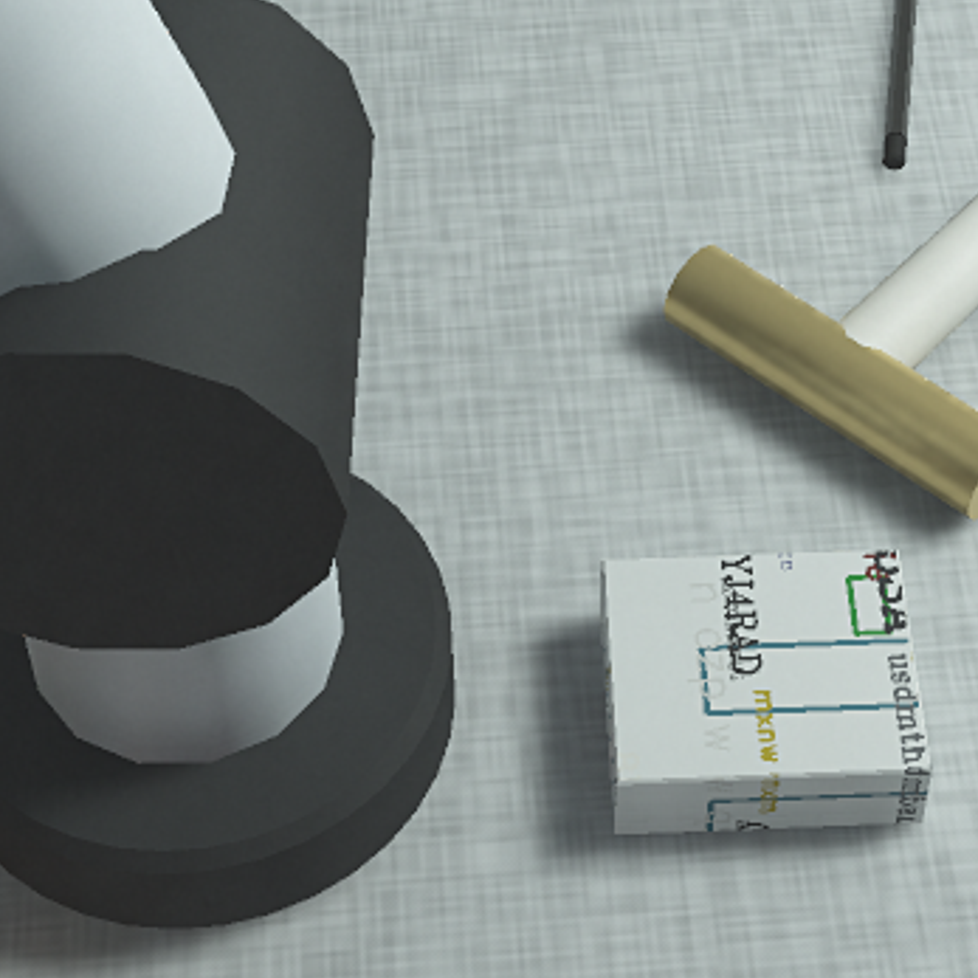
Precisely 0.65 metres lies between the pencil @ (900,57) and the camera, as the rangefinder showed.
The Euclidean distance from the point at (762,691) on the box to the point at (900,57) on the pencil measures 0.194 metres.
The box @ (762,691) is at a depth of 0.517 metres.
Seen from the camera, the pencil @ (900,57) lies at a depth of 0.65 metres.
